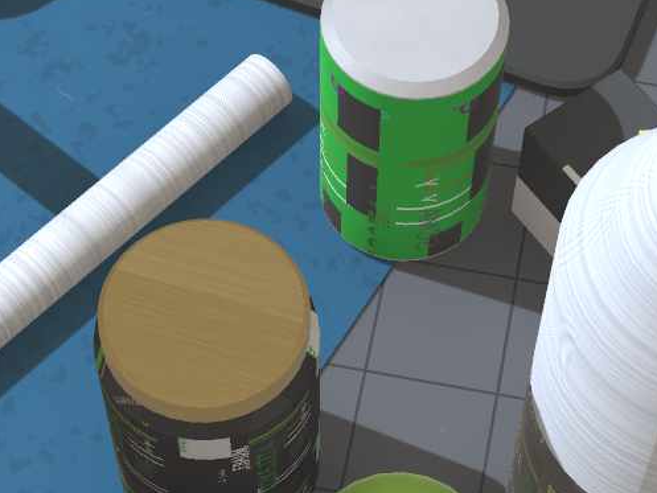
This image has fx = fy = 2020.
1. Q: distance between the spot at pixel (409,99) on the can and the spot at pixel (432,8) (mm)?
About 36 millimeters
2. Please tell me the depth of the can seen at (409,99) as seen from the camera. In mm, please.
About 690 millimeters
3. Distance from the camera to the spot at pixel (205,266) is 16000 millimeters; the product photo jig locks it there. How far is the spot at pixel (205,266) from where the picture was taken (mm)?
I think there's been a mix-up: it looks like 647 millimeters, not 16000 millimeters.
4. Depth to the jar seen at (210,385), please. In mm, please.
About 627 millimeters
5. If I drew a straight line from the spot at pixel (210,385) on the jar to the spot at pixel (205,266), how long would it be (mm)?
About 42 millimeters
